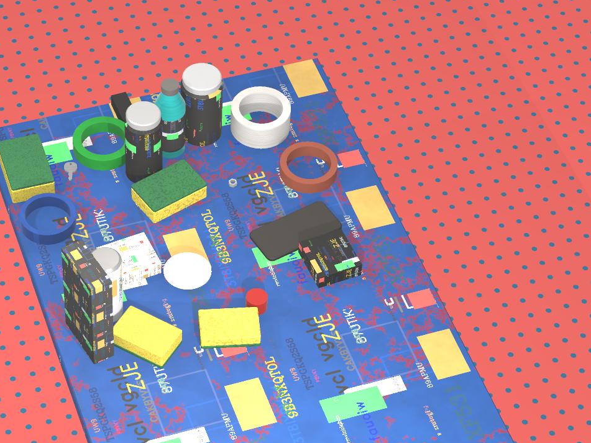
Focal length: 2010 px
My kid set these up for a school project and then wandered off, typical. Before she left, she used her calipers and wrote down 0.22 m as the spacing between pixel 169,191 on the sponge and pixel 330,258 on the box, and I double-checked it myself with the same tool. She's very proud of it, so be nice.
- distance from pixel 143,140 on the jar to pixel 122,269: 0.17 m
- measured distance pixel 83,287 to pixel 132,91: 1.04 m
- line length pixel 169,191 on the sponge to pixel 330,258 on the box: 0.22 m
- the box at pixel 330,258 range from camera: 2.42 m
